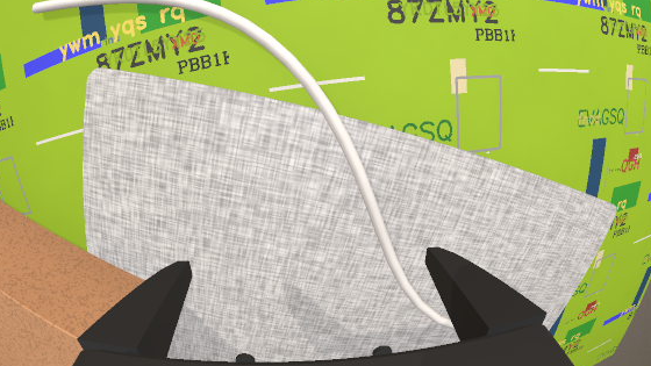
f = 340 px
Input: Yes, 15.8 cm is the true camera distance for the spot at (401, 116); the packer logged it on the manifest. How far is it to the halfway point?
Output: 7.9 cm
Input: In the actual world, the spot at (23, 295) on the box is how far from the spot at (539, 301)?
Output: 33.9 cm
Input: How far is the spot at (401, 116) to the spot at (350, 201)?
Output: 5 cm
